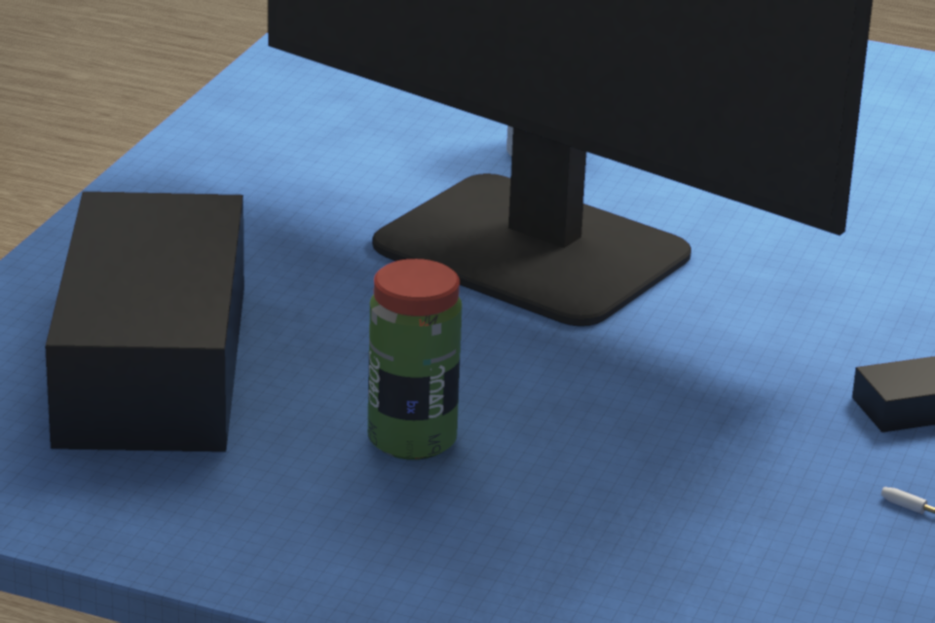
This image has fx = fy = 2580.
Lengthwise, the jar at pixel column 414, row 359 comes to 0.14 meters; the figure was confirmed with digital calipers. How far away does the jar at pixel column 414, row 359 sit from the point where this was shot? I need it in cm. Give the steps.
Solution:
True size ≈ 14.0 cm (your figure)
Edge pixels: (410, 459), (417, 259)
Size in pixels = √((417 - 410)² + (459 - 259)²) = 200 px
Depth = focal length · true size / size in pixels = 2580 · 14.0 / 200 = 180.6 cm
